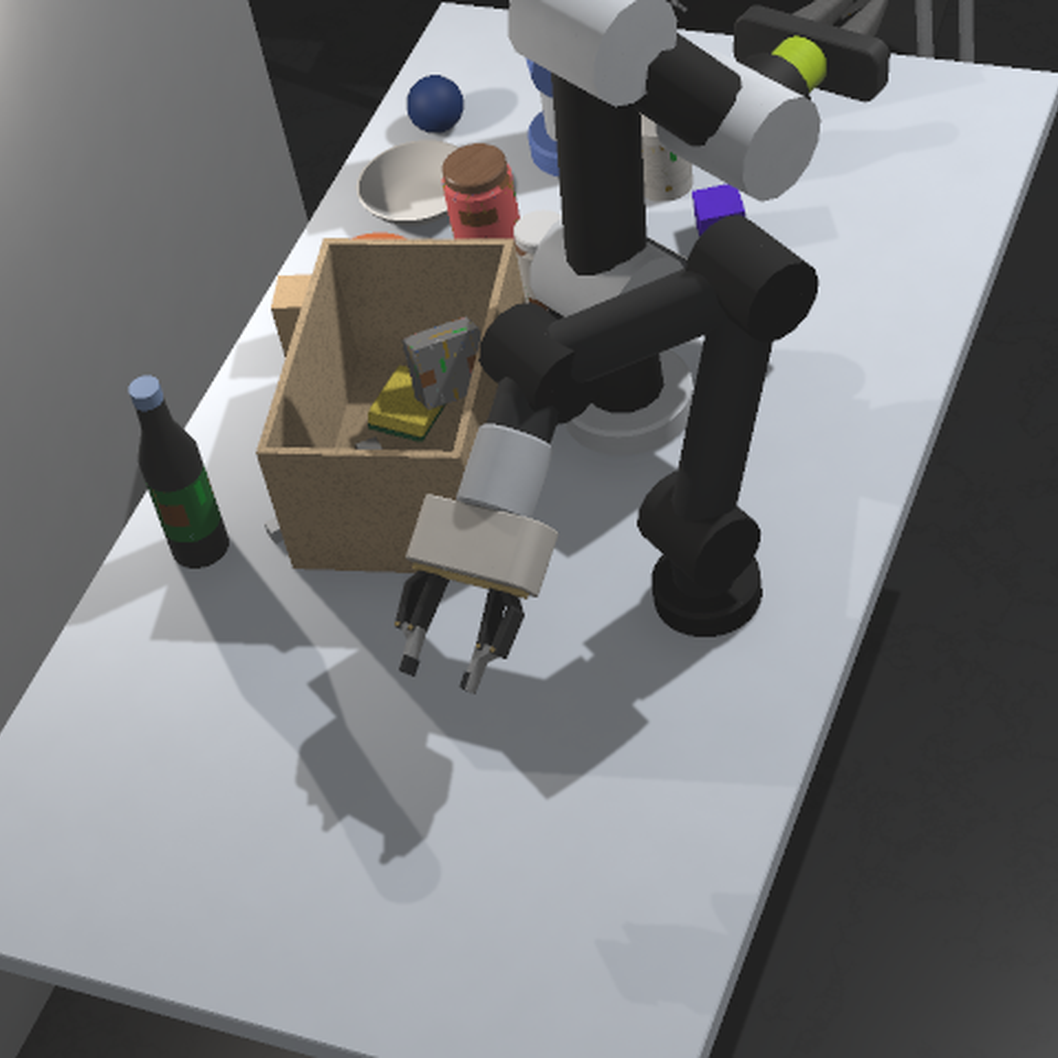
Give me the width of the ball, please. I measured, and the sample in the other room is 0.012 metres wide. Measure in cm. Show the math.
Depth ≈ 298.2 cm
Edge pixels: (415, 84), (456, 125)
Apparent span = sqrt((456 - 415)^2 + (125 - 84)^2) = 58 px
Focal length ≈ 2610 px
True span = depth * apparent span / focal length = 298.2 * 58 / 2610 = 6.6 cm
